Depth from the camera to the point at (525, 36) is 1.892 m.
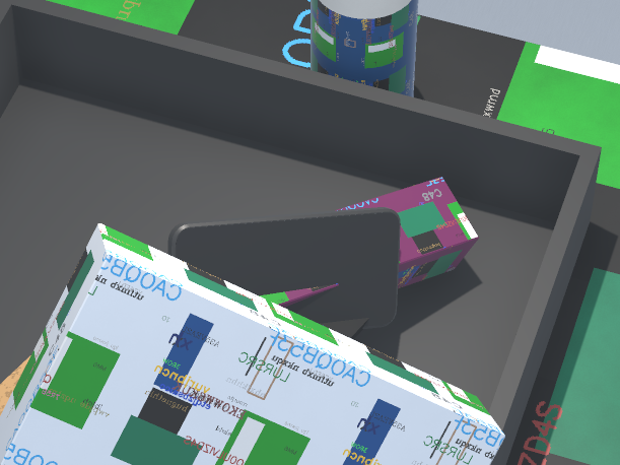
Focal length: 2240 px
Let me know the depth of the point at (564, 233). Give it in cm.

106.8 centimetres

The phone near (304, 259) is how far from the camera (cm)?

104.5 centimetres

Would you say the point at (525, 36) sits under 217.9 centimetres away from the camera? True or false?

true

